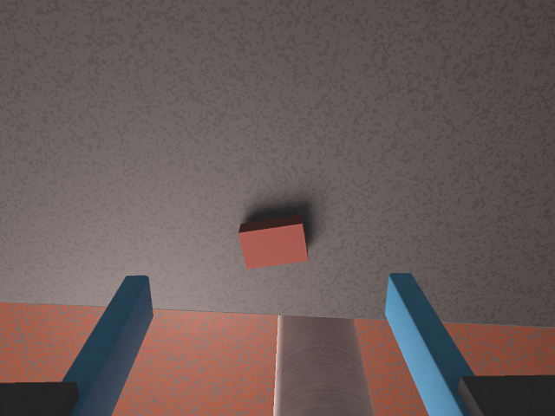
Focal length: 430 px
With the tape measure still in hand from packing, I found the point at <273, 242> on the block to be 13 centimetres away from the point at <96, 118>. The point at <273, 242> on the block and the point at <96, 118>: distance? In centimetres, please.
13 cm

